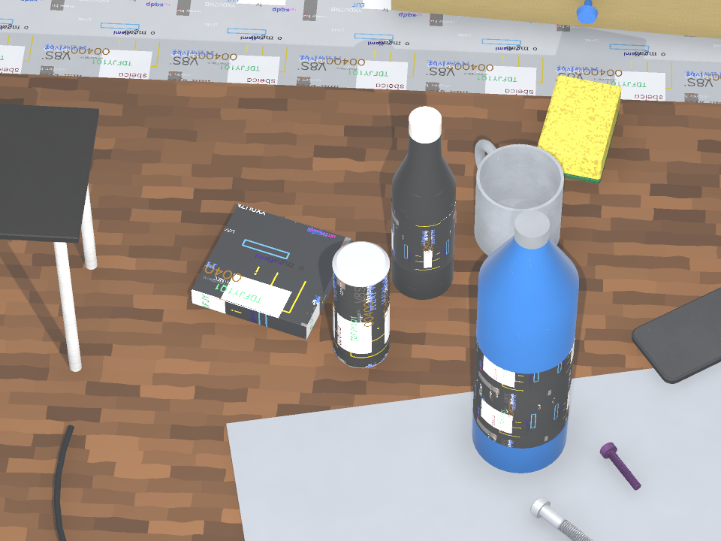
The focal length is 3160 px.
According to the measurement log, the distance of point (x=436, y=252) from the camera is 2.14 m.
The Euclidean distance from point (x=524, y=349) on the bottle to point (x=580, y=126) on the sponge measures 0.3 m.
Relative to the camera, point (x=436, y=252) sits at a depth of 2.14 m.
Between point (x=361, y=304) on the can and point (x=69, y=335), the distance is 0.2 m.
